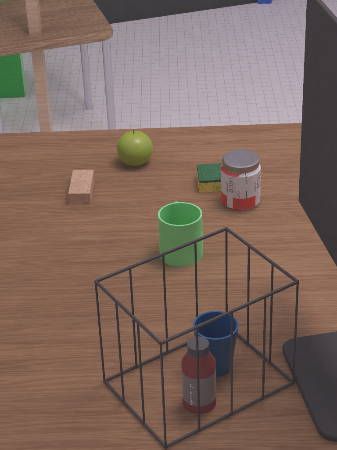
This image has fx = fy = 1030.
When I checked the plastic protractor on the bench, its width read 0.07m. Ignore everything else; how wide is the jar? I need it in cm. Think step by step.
Depth ≈ 189.0 cm
Opposite edges: (220, 179), (260, 179)
Size in pixels = 260 - 220 = 40 px
Real size = depth * size in pixels / focal length = 189.0 * 40 / 1030 = 7.3 cm
